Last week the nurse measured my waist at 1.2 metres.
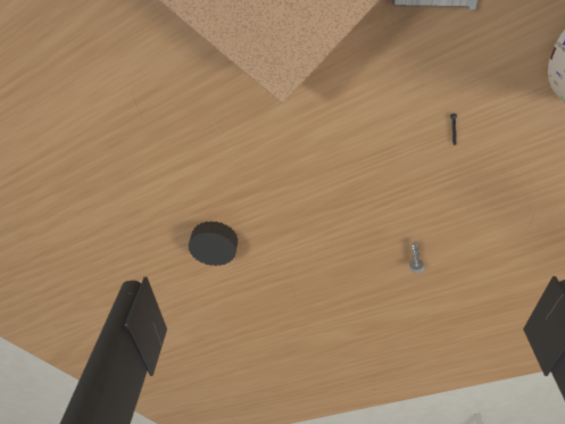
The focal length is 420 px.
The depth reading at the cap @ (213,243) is 0.392 metres.
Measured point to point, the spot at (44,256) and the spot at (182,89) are 0.25 metres apart.
